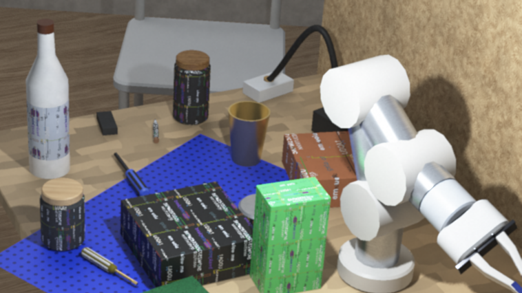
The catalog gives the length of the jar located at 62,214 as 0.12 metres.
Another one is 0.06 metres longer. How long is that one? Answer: 0.18 metres
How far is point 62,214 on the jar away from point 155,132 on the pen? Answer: 0.43 metres
